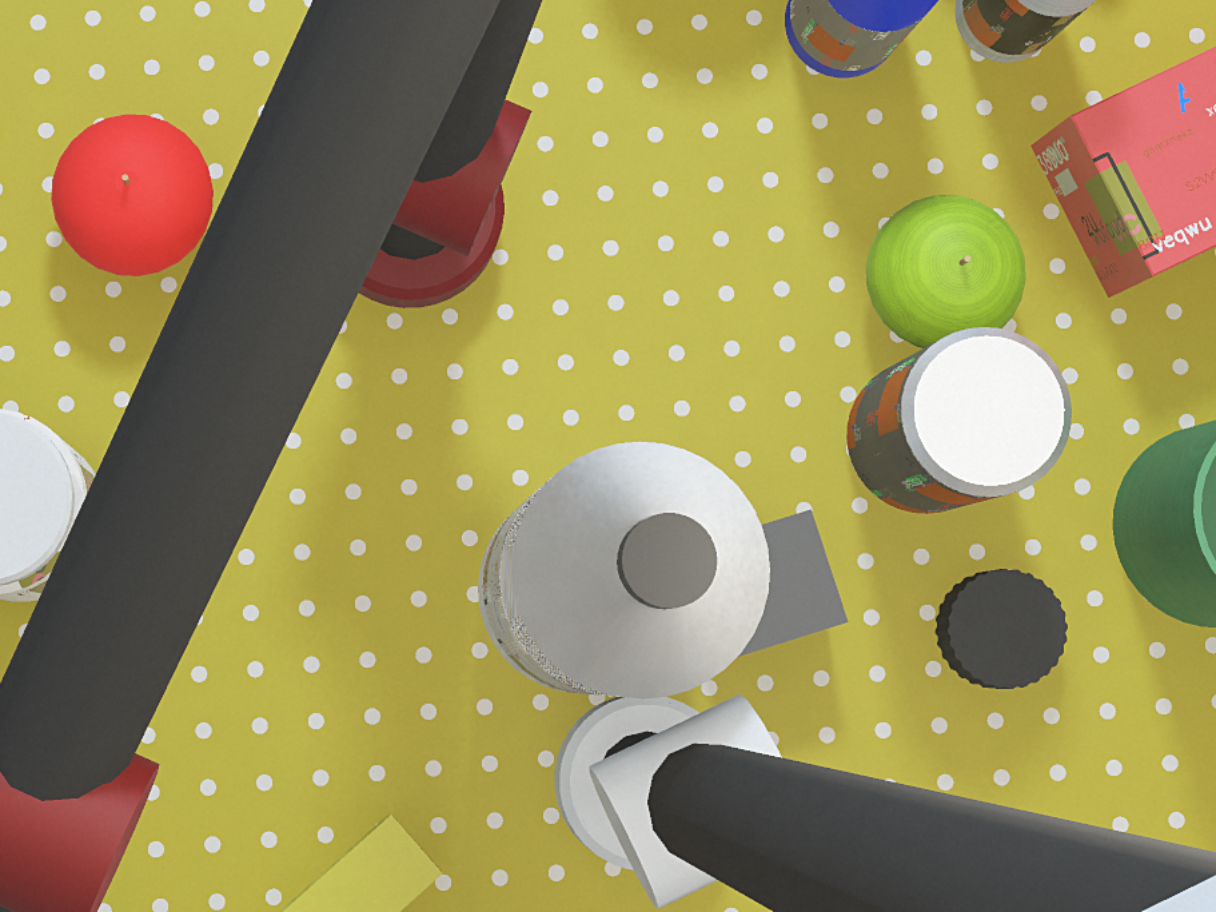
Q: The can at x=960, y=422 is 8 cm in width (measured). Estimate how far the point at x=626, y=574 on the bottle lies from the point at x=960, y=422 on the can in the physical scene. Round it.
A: approximately 32 cm
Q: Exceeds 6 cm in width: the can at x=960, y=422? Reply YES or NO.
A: YES
